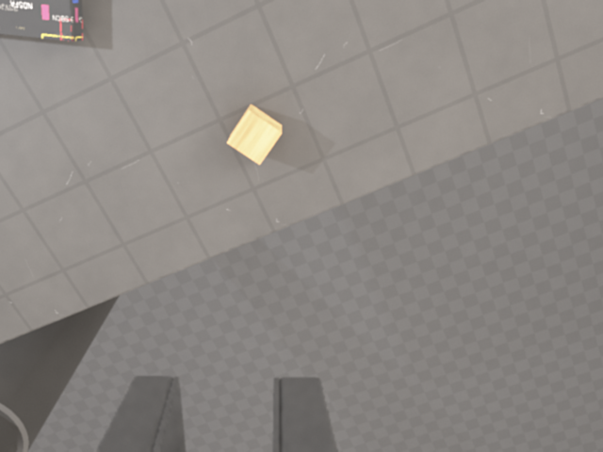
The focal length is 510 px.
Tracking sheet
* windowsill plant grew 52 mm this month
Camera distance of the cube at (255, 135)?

~333 mm

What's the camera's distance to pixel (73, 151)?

~358 mm

